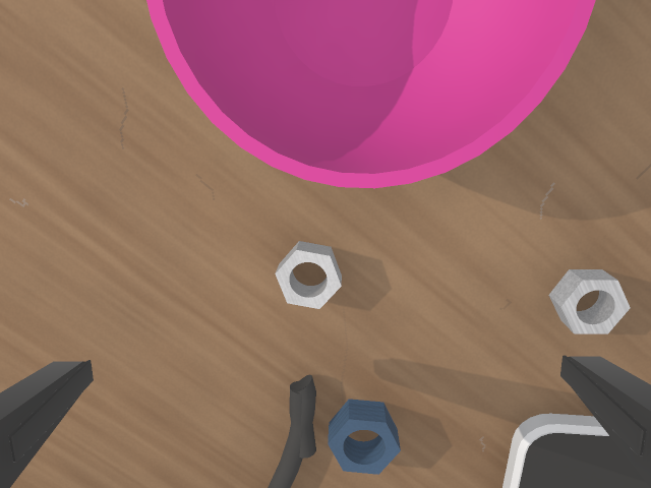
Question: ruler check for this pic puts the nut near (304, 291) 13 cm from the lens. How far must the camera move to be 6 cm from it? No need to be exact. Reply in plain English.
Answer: Going by the figure you gave, it's 7 cm.

